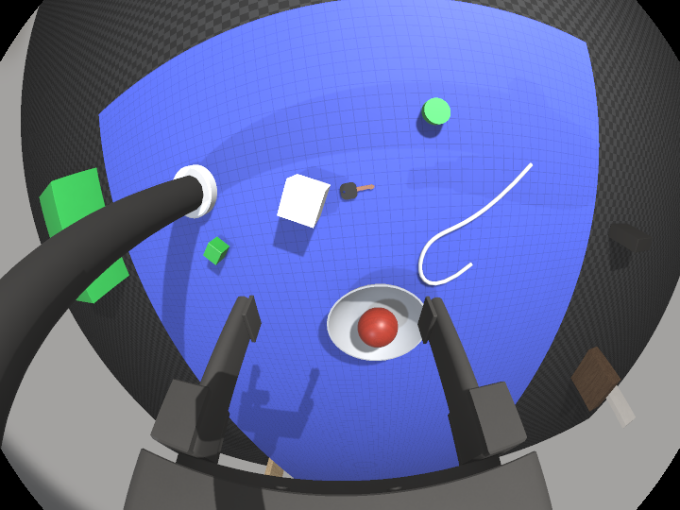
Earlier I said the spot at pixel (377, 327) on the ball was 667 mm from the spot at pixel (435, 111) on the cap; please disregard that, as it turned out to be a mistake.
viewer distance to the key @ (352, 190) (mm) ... 333
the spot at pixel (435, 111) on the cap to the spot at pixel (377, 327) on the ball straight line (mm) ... 318
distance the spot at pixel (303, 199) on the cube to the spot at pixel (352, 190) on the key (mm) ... 76
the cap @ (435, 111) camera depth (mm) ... 261
